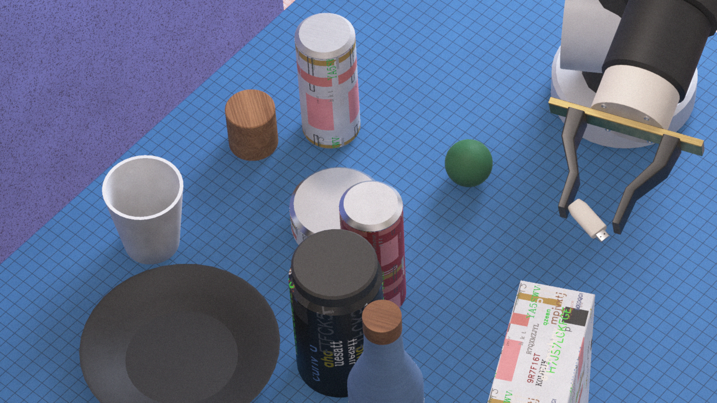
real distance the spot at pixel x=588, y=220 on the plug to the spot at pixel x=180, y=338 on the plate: 0.4 m
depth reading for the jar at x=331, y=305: 2.1 m
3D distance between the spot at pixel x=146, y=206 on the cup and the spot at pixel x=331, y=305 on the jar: 0.3 m
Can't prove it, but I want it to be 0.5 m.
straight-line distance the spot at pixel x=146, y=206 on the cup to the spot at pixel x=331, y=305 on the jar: 0.3 m
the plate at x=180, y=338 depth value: 2.2 m
